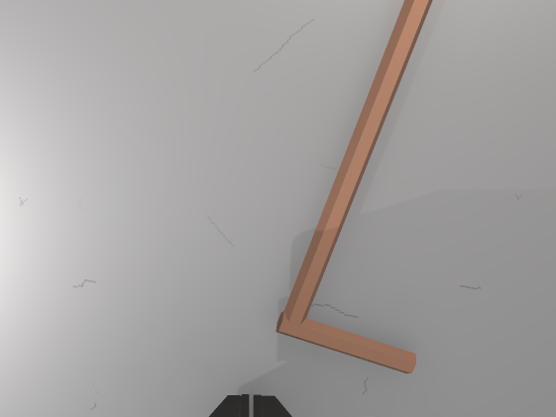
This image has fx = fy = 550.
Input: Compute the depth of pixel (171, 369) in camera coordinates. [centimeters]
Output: It's 11.3 cm away.
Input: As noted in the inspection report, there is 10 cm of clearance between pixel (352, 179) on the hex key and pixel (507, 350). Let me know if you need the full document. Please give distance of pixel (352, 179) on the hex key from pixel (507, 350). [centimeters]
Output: Straight line: 10 cm.
